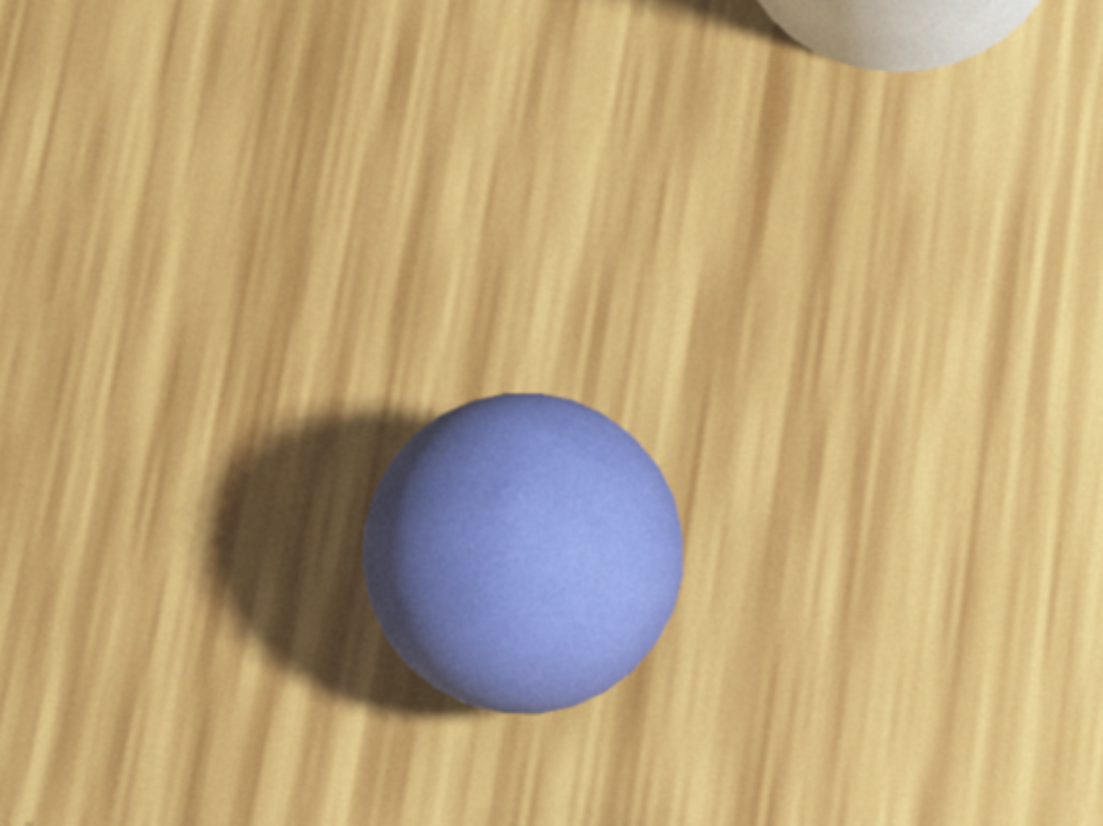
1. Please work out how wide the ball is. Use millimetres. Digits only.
56
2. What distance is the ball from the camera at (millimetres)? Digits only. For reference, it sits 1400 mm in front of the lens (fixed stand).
1400
